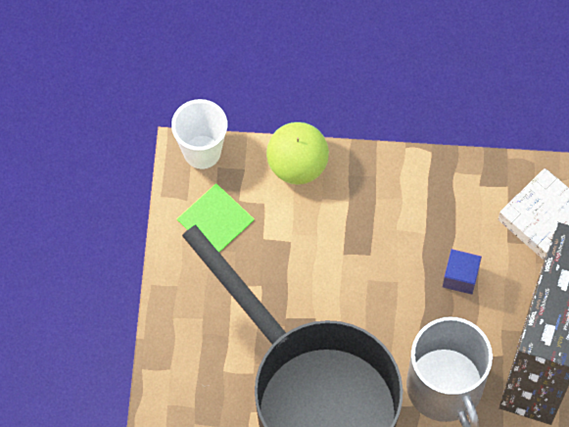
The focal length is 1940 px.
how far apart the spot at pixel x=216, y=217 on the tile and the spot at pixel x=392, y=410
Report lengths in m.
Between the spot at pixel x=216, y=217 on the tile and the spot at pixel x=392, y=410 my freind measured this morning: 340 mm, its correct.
0.34m
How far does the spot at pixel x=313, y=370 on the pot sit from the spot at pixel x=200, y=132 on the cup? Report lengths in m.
0.36m
